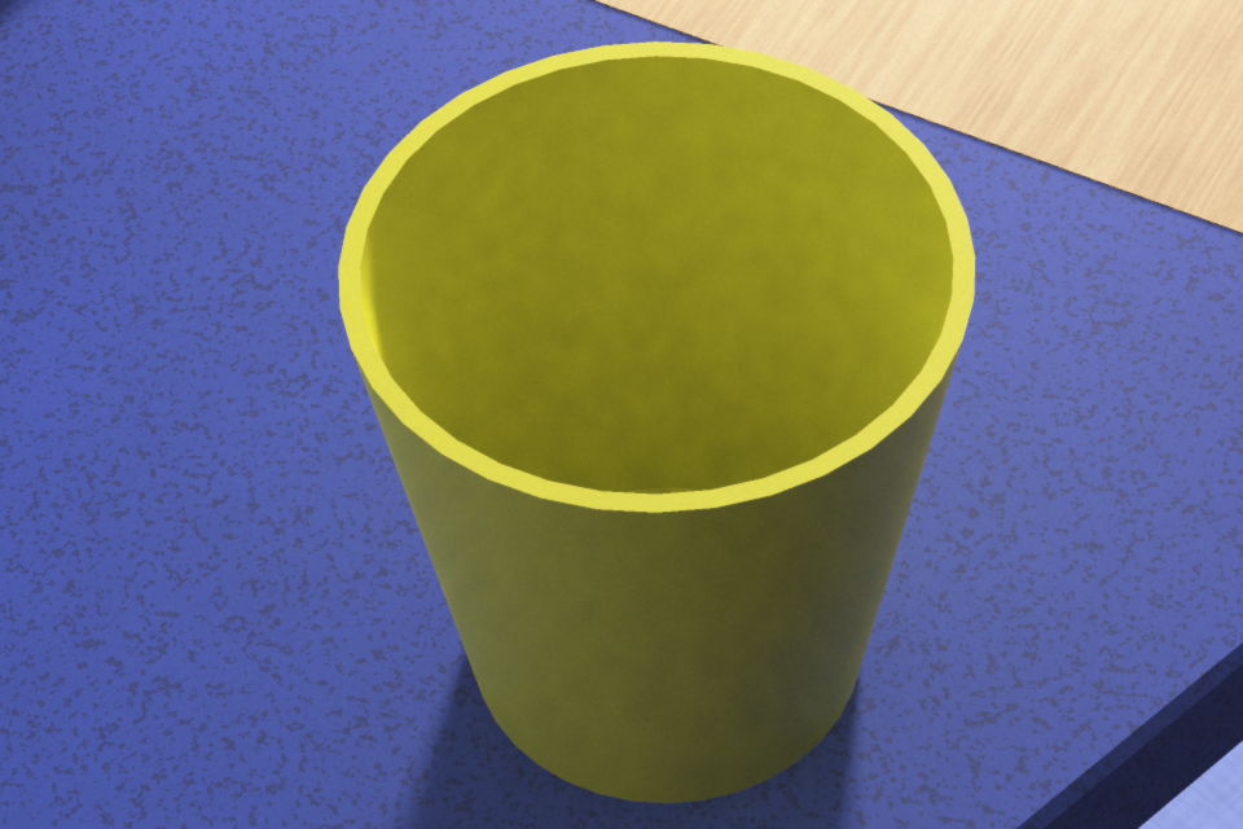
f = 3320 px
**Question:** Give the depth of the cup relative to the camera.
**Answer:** About 52.2 cm.

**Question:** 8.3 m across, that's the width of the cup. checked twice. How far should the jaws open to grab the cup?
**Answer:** About 8.3 cm, going by the photo. Is 8.3 m a typo?

